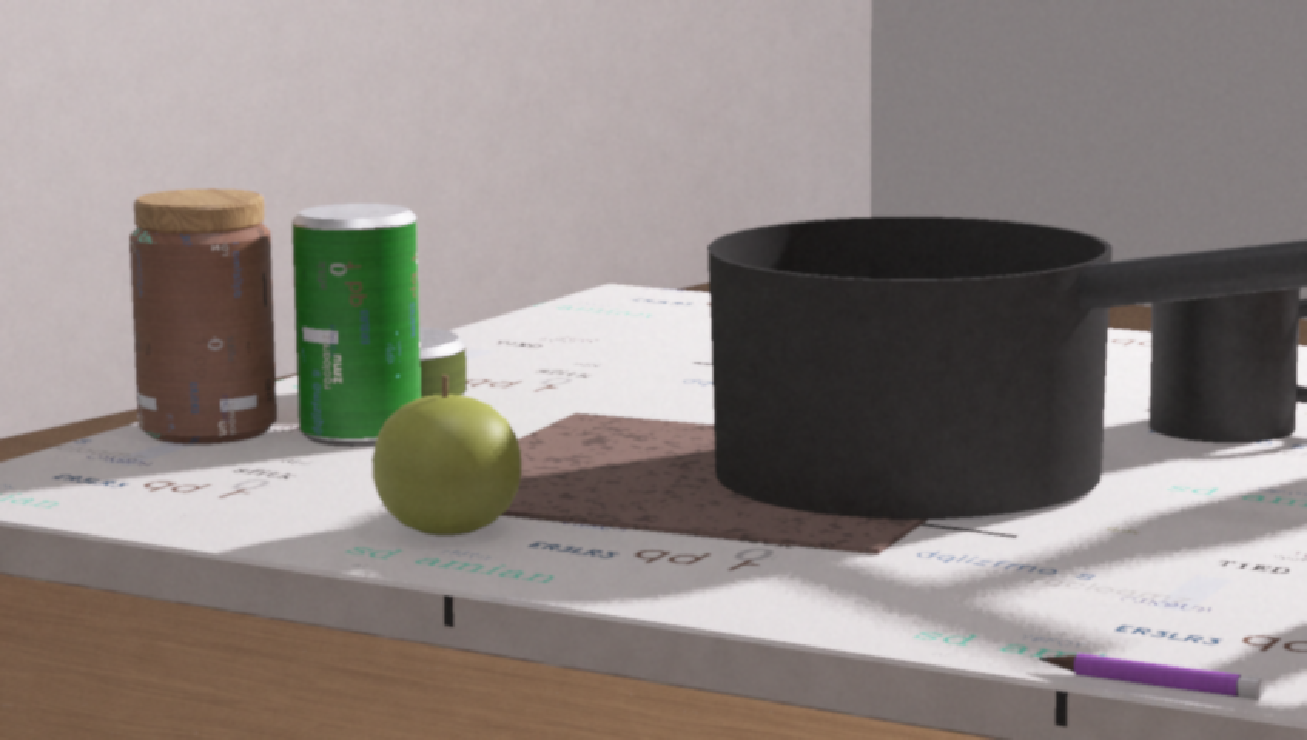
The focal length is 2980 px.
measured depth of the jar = 1575 mm
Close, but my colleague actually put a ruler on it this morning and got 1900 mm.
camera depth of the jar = 1900 mm
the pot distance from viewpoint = 1678 mm
